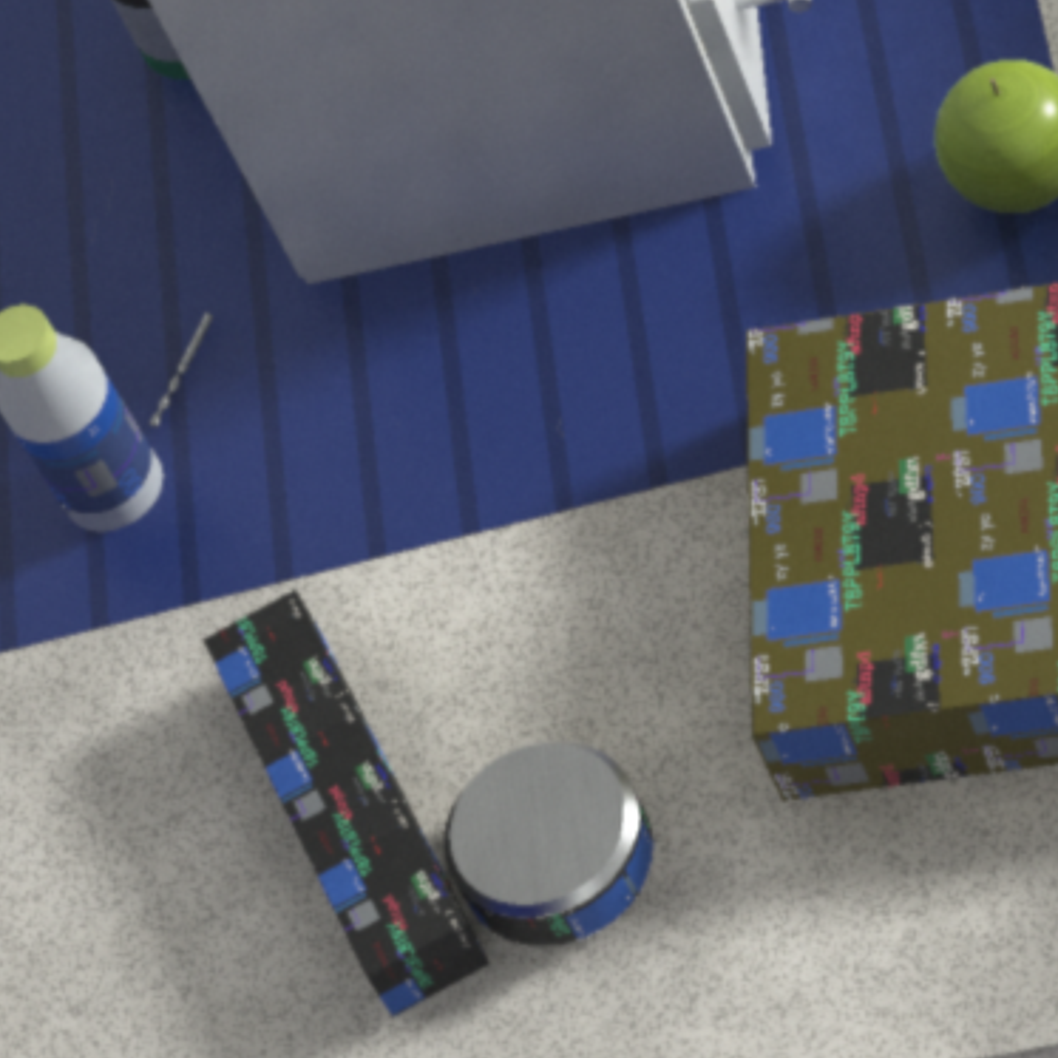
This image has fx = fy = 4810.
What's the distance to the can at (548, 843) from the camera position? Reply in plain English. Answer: In camera coordinates, the can at (548, 843) has a depth of 2.02 m.
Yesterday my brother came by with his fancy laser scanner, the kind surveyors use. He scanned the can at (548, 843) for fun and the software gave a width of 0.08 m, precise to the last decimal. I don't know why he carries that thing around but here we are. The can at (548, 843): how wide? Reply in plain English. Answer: The width of the can at (548, 843) is 0.08 m.
